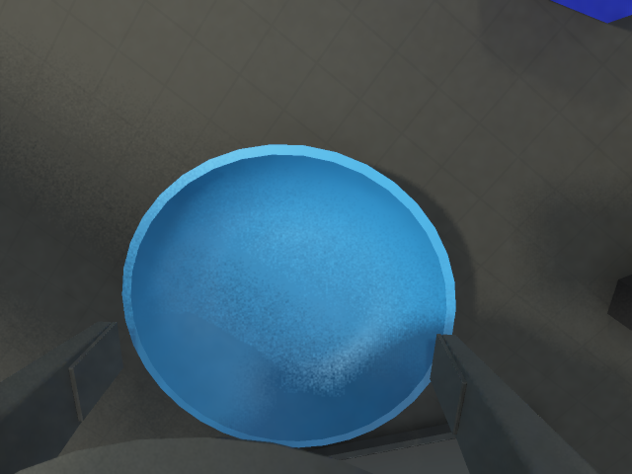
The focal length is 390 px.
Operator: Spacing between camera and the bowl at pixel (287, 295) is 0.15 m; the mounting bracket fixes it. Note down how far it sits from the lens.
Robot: 0.15 m
